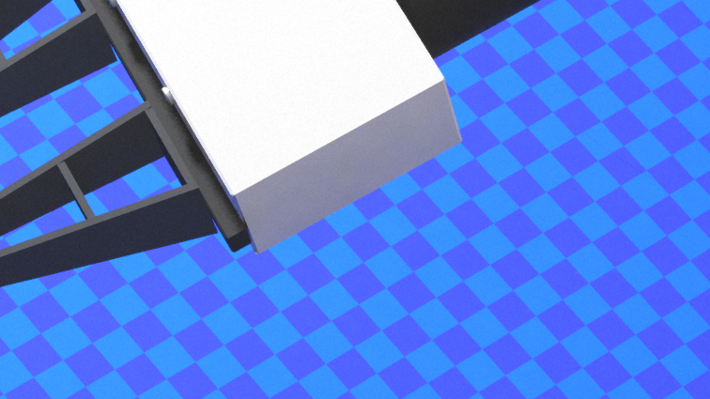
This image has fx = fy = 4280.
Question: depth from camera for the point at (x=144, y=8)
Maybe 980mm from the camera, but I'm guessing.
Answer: around 1129mm

